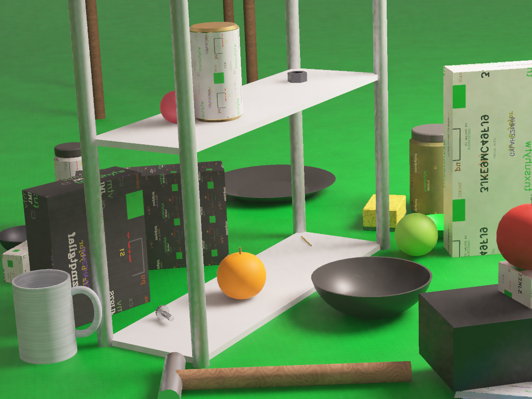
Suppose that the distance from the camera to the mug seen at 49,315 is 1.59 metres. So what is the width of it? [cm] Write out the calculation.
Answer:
Distance from the camera = 159.0 cm (from the question)
Endpoints: (16, 319), (101, 310)
Apparent size = √((101 - 16)² + (319 - 310)²) = 85 px
Focal length ≈ 1240 px
True size = distance from the camera · apparent size / focal length = 159.0 · 85 / 1240 = 10.9 cm
